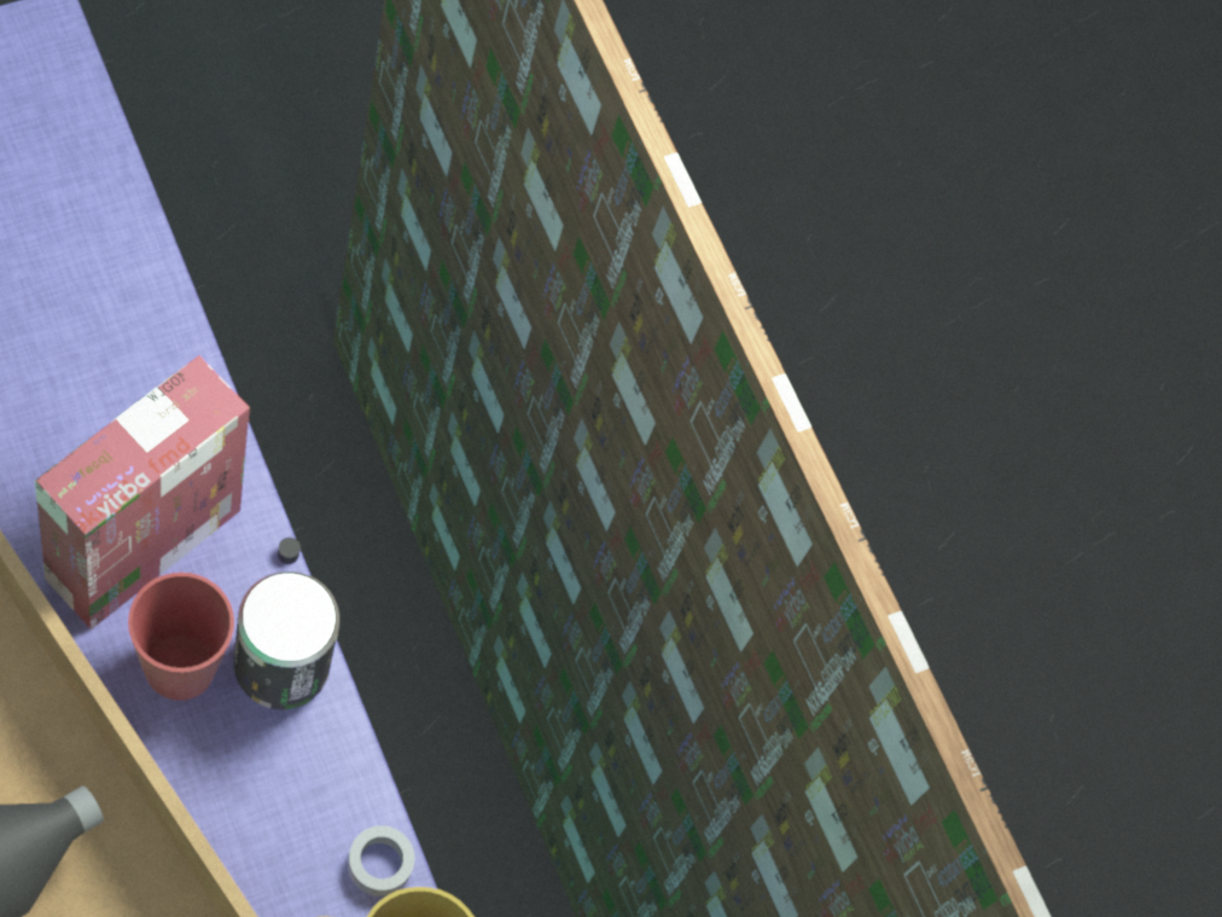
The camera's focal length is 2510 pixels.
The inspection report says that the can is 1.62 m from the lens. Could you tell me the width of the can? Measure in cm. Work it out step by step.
Distance ≈ 162.0 cm (as stated)
Endpoints: (237, 630), (334, 650)
Span in pixels = √((334 − 237)² + (650 − 630)²) = 99 px
True span = distance × span in pixels ÷ focal length = 162.0 × 99 ÷ 2510 = 6.4 cm
